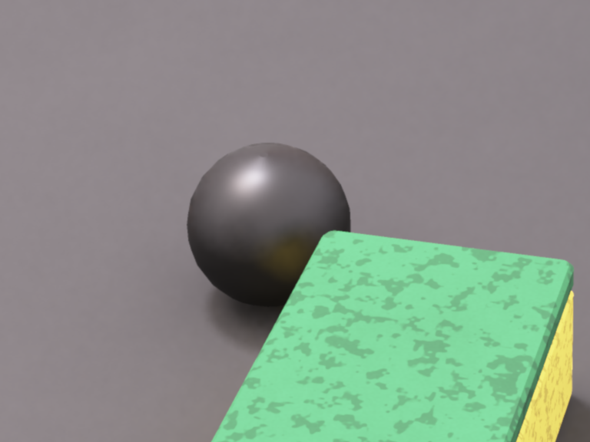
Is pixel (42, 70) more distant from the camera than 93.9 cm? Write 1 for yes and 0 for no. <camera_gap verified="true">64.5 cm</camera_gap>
0
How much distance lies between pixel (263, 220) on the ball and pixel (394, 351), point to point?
6.7 cm
